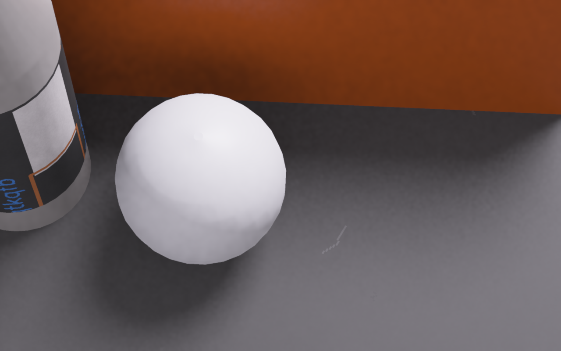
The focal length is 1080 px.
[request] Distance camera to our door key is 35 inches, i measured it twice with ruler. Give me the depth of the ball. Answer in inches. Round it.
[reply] about 13 inches
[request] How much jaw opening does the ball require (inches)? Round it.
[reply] about 2 inches
